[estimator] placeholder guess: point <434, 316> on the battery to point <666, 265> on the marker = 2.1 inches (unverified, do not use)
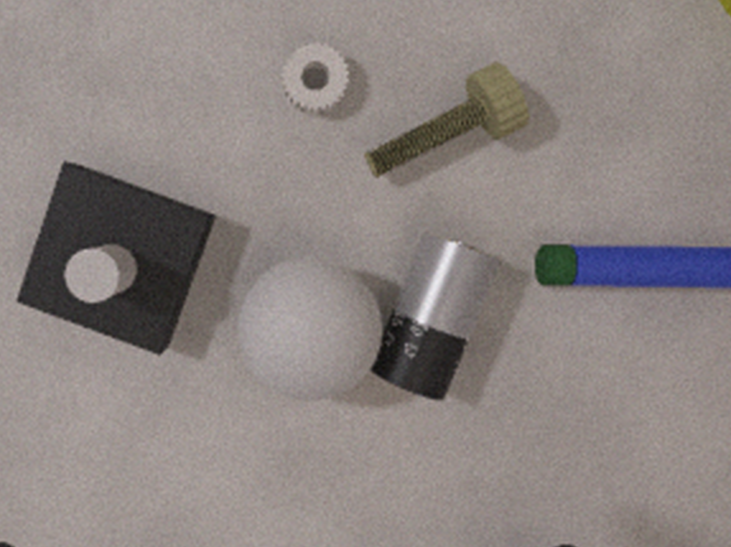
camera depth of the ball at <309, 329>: 10.2 inches
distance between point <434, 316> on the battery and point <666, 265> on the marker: 3.9 inches
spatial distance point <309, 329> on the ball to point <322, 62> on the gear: 4.4 inches
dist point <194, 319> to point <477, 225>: 5.1 inches
